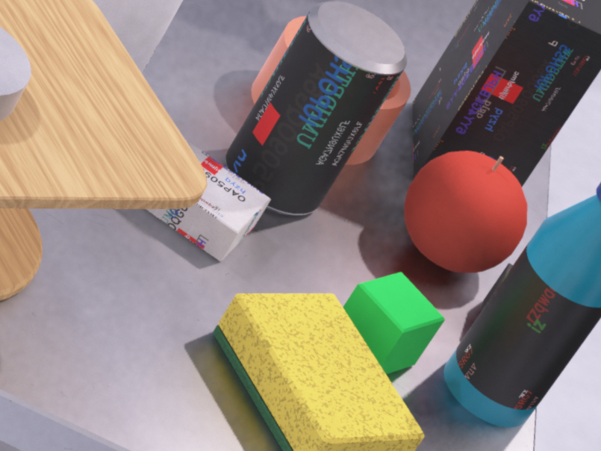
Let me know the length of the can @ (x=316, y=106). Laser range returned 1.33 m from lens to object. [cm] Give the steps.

Depth = 133.0 cm (from the question)
Edge pixels: (262, 192), (372, 14)
Size in the image = sqrt((372 - 262)^2 + (192 - 14)^2) = 209 px
Focal length: about 2390 px
Actual size = depth * size in the image / focal length = 133.0 * 209 / 2390 = 11.6 cm
